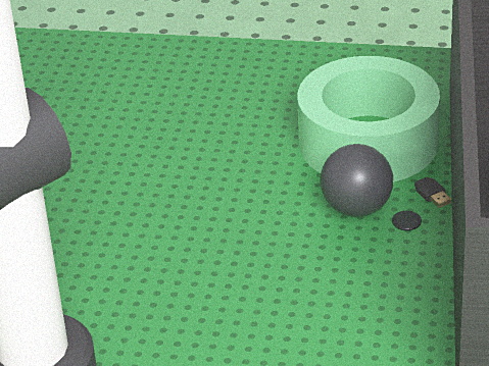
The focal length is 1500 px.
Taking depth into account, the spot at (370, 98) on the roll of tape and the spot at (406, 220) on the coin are 14.7 centimeters apart.
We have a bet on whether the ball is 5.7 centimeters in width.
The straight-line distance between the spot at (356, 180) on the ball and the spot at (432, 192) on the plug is 7.8 centimeters.
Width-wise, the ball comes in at 5.4 centimeters.
